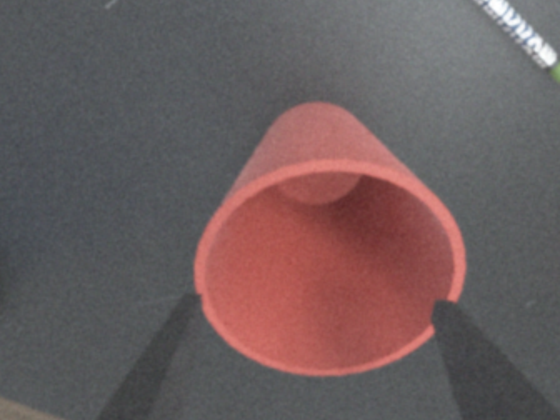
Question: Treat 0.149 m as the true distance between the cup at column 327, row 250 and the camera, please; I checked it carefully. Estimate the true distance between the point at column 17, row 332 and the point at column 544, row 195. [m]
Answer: It comes to 0.266 m.

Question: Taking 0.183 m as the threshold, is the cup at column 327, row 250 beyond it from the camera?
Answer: no

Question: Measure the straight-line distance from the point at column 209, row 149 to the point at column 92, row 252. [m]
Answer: It comes to 0.078 m.

